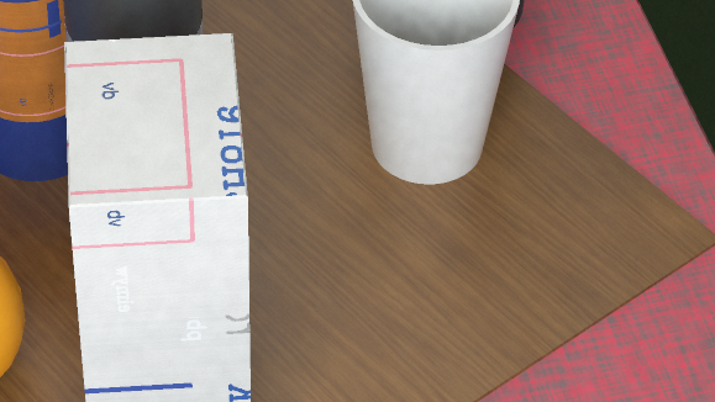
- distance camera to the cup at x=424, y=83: 1.17 m
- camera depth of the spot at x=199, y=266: 1.01 m
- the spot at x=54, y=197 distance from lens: 1.22 m
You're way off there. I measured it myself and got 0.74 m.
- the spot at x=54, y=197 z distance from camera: 0.74 m
